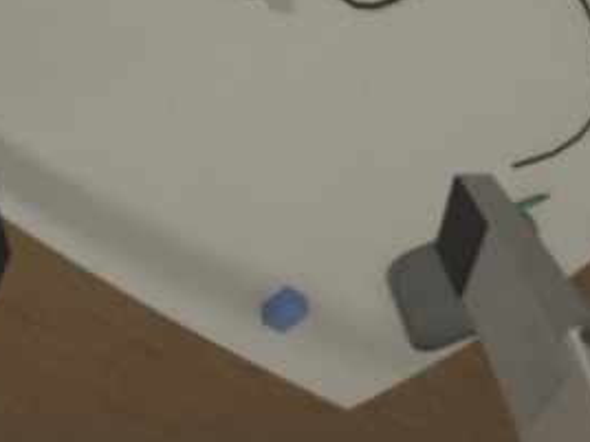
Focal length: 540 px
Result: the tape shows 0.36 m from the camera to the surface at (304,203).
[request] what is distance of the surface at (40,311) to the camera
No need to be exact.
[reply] The camera is 1.15 m from the surface at (40,311).
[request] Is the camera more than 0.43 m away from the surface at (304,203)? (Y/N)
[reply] N
